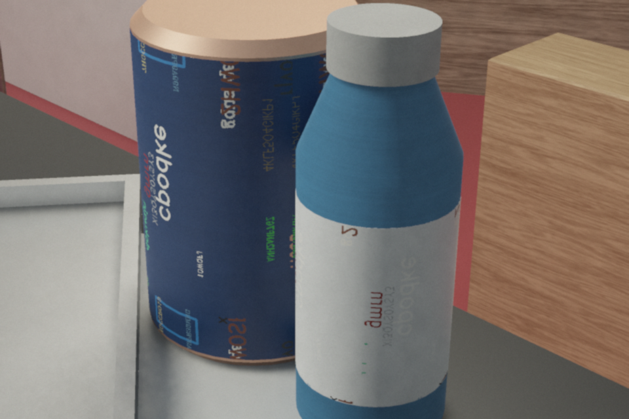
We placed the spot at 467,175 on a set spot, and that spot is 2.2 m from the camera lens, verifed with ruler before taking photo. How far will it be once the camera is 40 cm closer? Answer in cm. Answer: 180 cm
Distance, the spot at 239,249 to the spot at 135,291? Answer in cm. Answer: 5.1 cm
